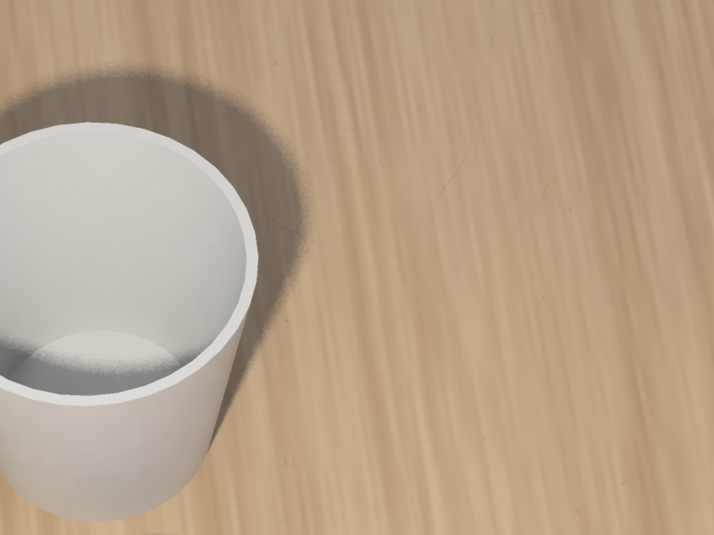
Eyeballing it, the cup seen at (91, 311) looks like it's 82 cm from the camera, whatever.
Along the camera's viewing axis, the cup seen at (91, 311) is 123.6 cm out.
